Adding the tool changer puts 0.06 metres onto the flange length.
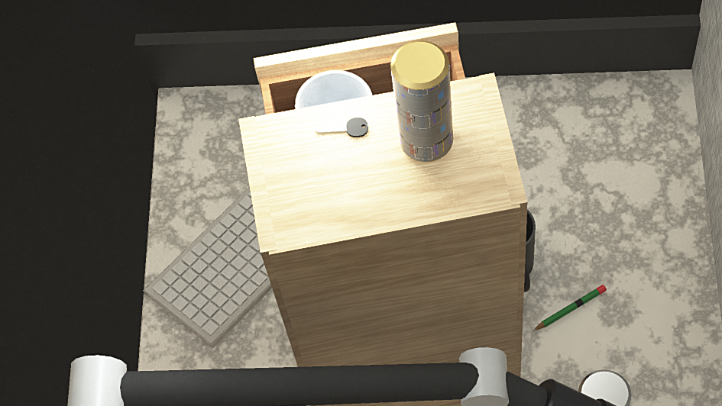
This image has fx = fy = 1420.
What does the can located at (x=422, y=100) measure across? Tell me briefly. I'd say 0.05 metres.
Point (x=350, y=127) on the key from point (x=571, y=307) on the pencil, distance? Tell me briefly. roughly 0.61 metres
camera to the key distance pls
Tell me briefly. Estimated at 1.4 metres.
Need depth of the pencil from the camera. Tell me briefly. Looks like 1.93 metres.
